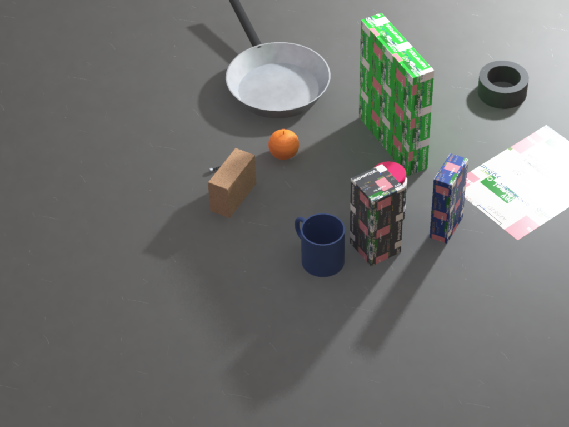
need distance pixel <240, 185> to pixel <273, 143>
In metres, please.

Around 0.15 meters

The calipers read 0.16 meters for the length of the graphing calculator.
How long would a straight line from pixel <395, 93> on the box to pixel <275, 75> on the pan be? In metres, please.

Around 0.42 meters

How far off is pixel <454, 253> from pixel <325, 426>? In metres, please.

Around 0.51 meters

